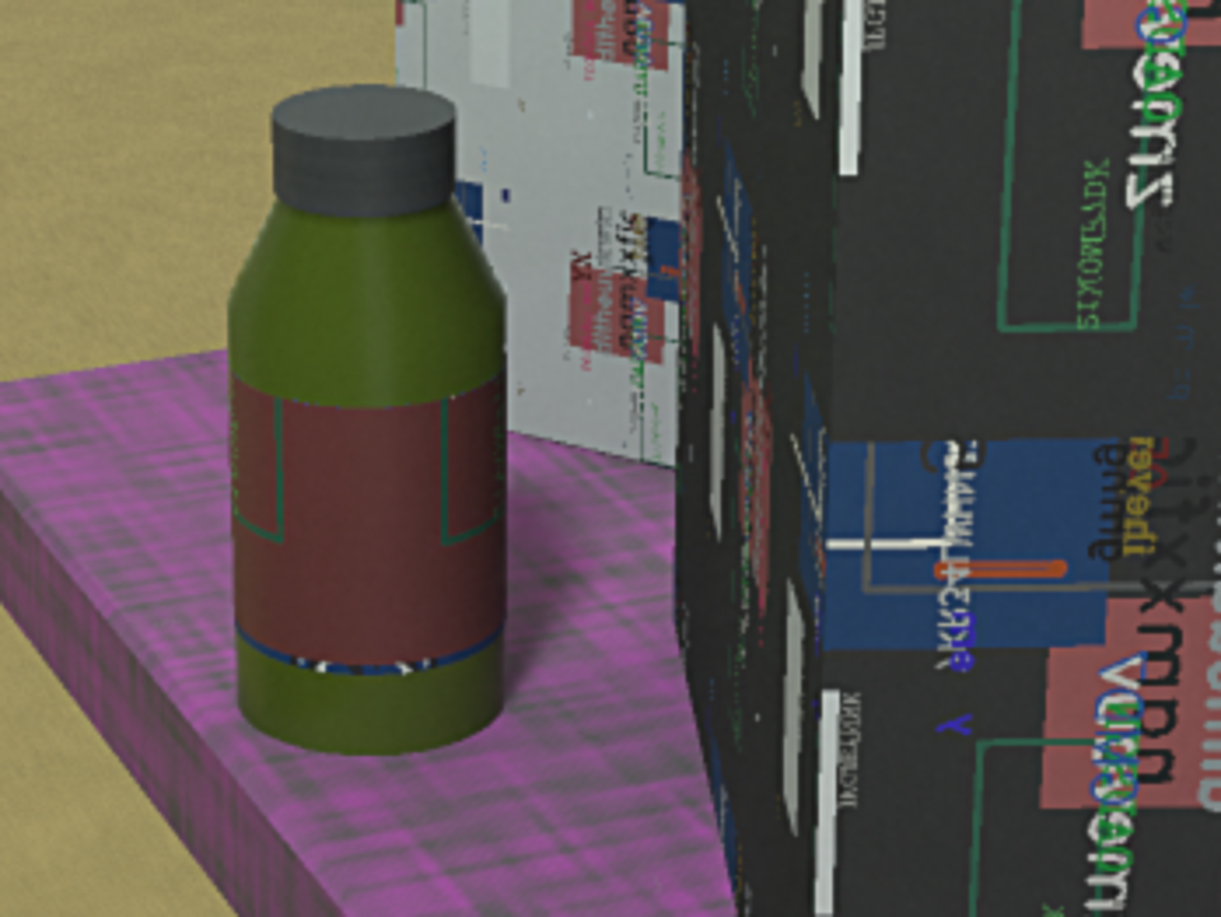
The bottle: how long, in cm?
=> 11.1 cm.
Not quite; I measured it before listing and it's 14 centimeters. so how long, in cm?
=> 14 cm.
